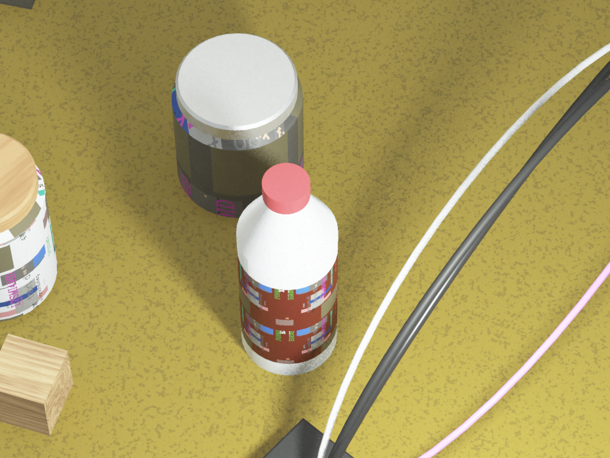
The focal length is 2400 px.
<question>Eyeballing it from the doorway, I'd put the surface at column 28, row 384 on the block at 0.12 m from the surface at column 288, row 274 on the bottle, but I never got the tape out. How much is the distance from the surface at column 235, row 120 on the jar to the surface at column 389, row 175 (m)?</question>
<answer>0.15</answer>
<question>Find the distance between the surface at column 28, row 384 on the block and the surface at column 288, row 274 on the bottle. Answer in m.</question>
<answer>0.19</answer>
